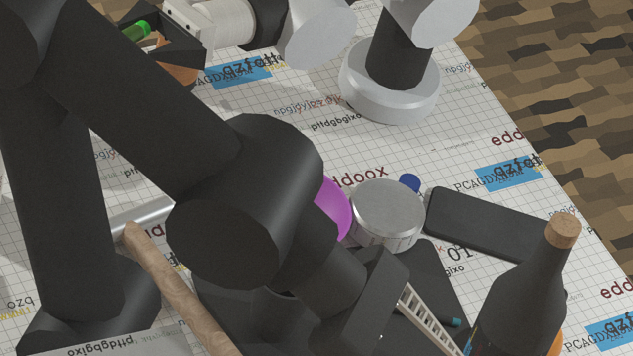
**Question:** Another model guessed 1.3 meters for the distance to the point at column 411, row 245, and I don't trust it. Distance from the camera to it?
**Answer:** 2.1 meters

